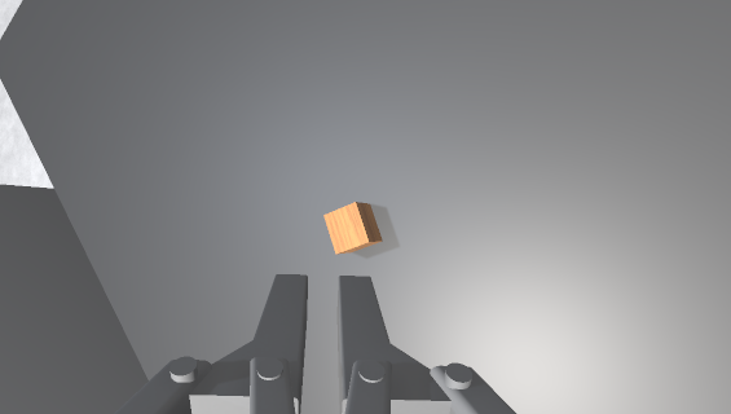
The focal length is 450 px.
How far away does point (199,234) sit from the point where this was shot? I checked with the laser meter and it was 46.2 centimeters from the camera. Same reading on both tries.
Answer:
46.2 centimeters.
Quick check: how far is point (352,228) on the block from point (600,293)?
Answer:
17.9 centimeters.
